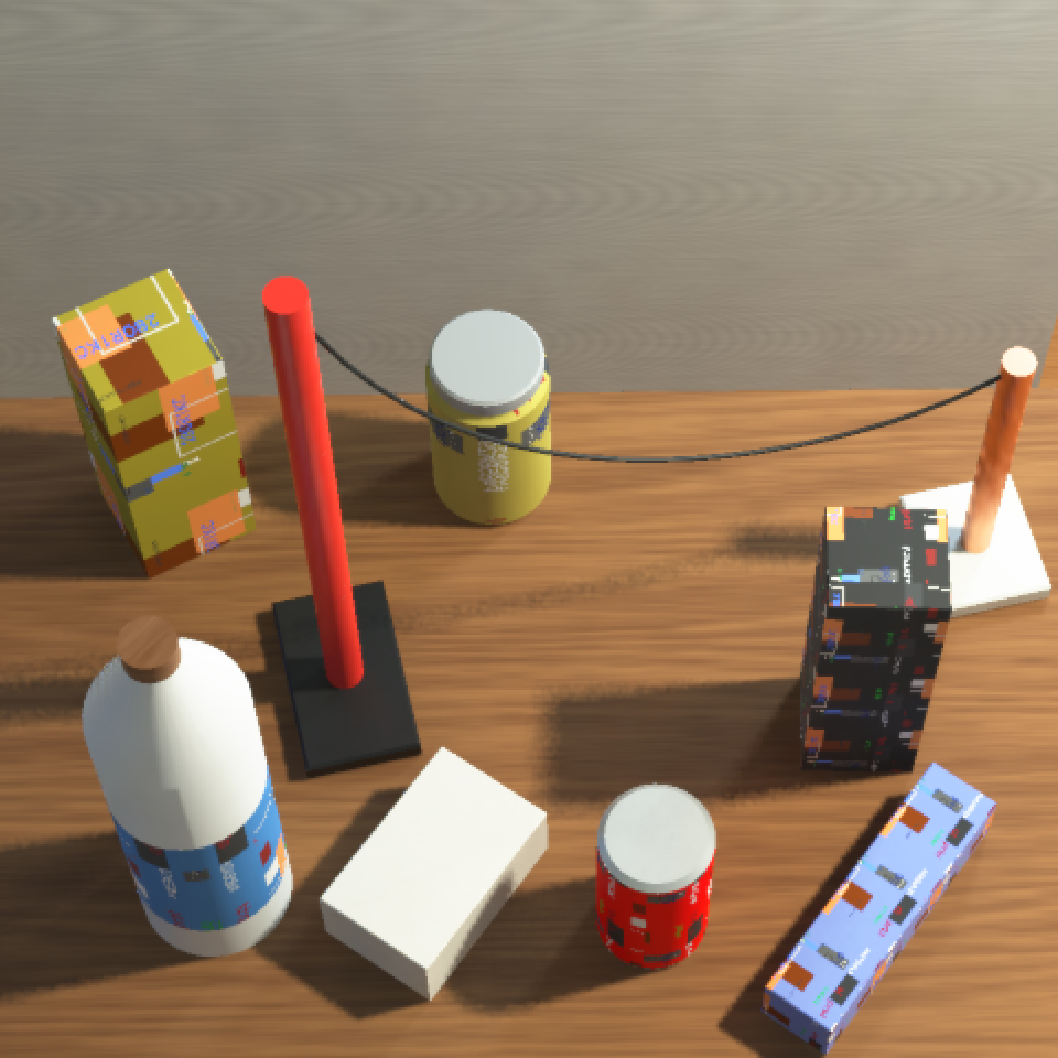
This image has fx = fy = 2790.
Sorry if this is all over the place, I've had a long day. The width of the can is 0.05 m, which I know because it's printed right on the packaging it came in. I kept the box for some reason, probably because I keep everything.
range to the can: 1.23 m
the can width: 0.05 m
